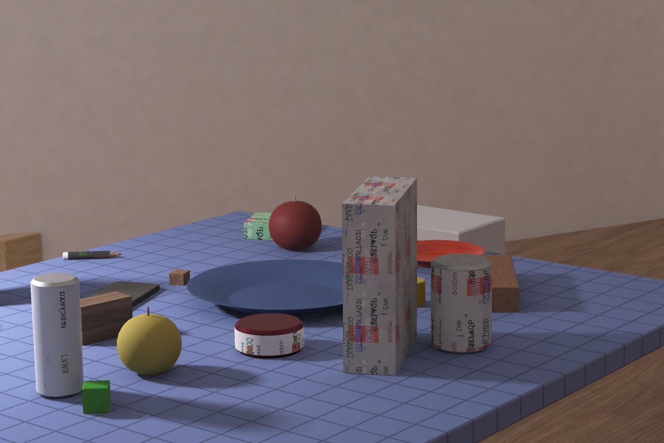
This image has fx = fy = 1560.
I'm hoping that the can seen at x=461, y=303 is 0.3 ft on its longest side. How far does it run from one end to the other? 0.4 ft
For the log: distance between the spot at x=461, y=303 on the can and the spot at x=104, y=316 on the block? 1.5 ft
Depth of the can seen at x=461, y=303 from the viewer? 6.1 ft
